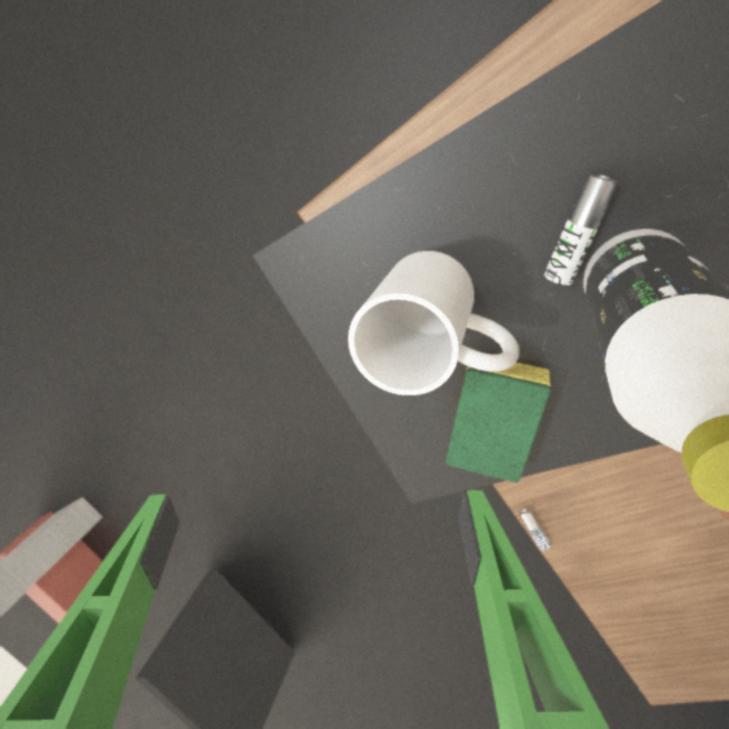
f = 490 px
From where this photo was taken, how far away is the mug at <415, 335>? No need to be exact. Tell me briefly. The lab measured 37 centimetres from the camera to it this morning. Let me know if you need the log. The camera is 37 centimetres from the mug at <415, 335>.
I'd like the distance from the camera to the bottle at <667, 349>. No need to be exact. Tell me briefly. The camera is 19 centimetres from the bottle at <667, 349>.
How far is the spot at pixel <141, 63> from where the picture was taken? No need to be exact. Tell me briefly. The camera is 122 centimetres from the spot at pixel <141, 63>.
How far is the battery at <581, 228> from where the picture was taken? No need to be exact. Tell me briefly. Depth: 30 centimetres.
